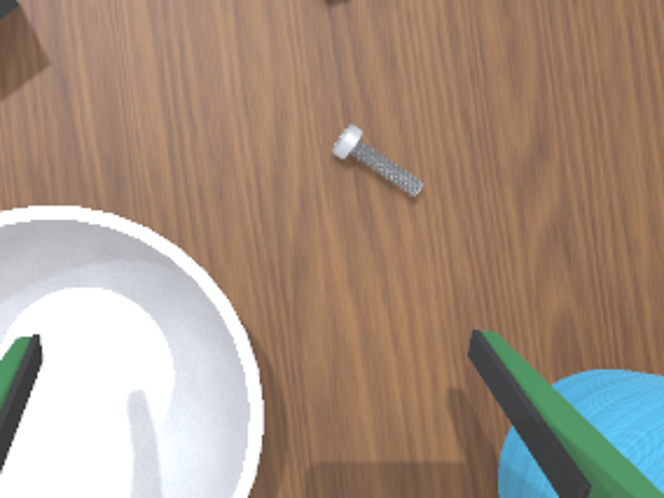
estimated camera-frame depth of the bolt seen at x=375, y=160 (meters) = 0.18
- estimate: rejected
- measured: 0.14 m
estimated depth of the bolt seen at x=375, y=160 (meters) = 0.14
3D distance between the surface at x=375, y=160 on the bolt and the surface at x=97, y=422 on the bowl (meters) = 0.08
